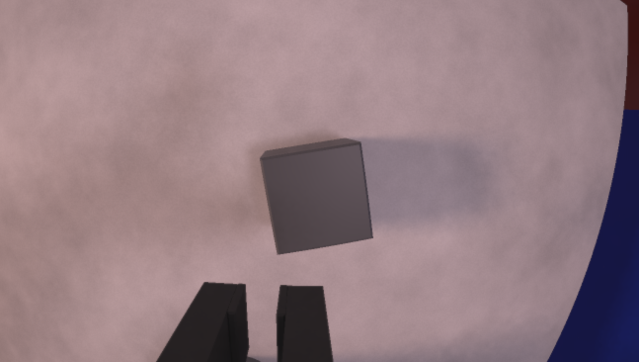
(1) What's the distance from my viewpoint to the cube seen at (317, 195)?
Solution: around 14.8 cm
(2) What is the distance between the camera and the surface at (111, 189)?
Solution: around 18.1 cm
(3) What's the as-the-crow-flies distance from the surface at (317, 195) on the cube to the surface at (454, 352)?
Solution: around 16.7 cm
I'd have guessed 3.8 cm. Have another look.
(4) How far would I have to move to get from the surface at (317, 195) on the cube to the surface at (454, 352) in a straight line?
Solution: around 16.7 cm
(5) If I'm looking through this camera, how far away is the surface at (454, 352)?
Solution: around 21.9 cm
